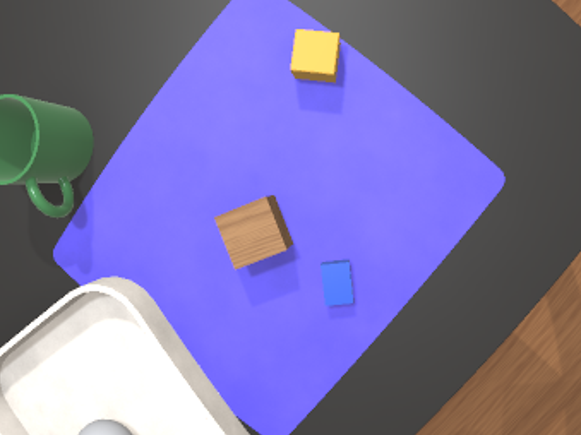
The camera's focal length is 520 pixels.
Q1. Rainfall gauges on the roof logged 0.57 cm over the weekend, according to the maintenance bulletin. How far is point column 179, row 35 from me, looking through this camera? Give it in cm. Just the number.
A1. 45.2

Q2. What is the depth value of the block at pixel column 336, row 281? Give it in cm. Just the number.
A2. 43

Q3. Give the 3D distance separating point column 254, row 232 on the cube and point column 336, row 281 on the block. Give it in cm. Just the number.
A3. 8.2

